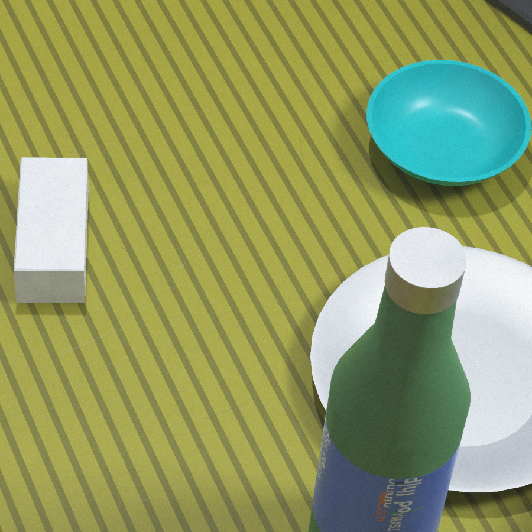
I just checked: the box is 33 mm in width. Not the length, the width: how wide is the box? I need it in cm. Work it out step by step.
Real size ≈ 3.3 cm, as given
No estimate is needed, so the answer is 3.3 cm.
